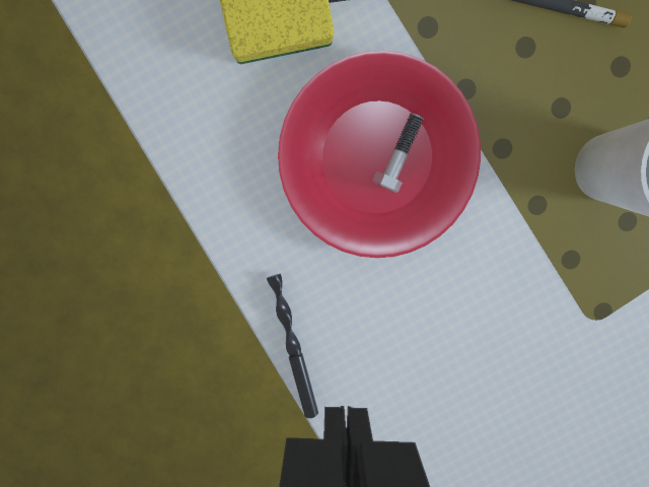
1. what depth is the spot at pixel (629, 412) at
The depth is 409 mm.
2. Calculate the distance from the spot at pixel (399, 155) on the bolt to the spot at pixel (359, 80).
Approximately 62 mm.
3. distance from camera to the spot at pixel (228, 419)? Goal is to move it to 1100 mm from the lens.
Maybe 1134 mm.
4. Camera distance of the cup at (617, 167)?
I'd say 311 mm.
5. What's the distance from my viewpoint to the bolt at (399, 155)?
About 348 mm from the camera.
